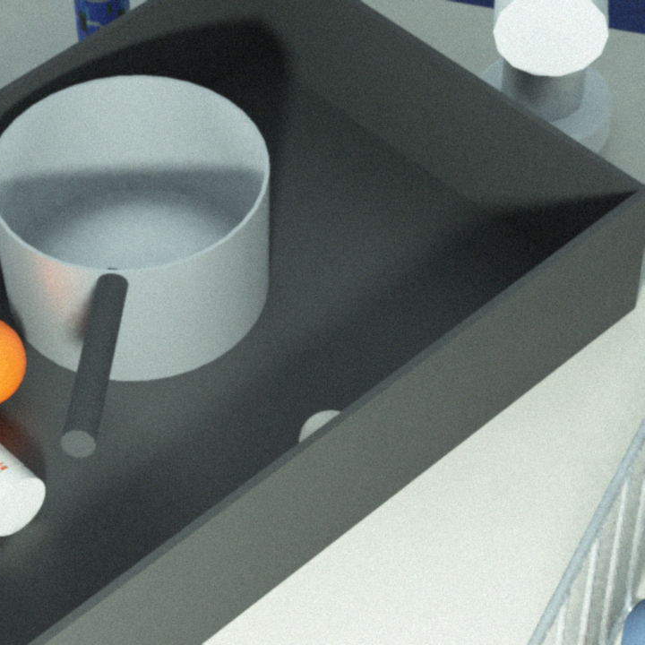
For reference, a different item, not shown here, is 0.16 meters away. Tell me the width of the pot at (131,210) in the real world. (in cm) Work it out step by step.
Depth: about 159.0 cm
Endpoints: (5, 285), (268, 232)
Size in the image = sqrt((268 - 5)^2 + (285 - 232)^2) = 268 px
Focal length: about 2240 px
Real size = depth * size in the image / focal length = 159.0 * 268 / 2240 = 19.0 cm
